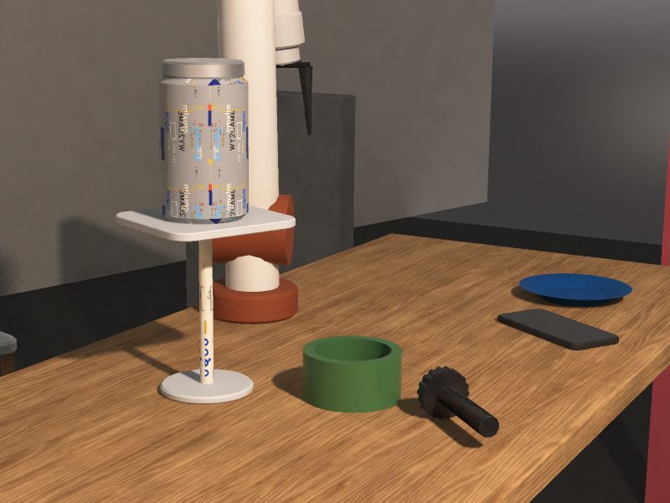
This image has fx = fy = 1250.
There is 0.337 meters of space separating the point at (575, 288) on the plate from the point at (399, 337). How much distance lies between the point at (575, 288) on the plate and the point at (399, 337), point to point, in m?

0.337

